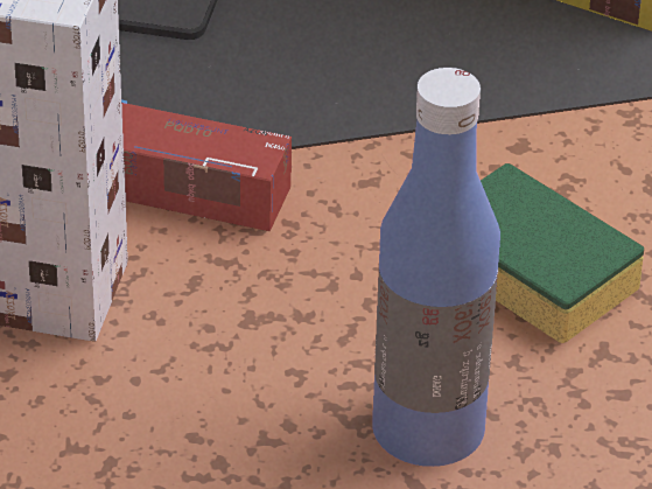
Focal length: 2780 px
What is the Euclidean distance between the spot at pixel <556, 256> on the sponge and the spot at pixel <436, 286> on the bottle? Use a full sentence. In the real scene, the spot at pixel <556, 256> on the sponge and the spot at pixel <436, 286> on the bottle are separated by 0.18 meters, point to point.
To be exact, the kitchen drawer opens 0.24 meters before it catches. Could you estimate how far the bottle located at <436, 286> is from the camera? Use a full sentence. The bottle located at <436, 286> sits 1.38 meters from the camera.
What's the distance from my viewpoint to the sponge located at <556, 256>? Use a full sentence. The camera sees the sponge located at <556, 256> at a depth of 1.55 meters.
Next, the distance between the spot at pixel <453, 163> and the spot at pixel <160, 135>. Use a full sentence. Measured in 3D, the distance from the spot at pixel <453, 163> to the spot at pixel <160, 135> is 0.3 meters.
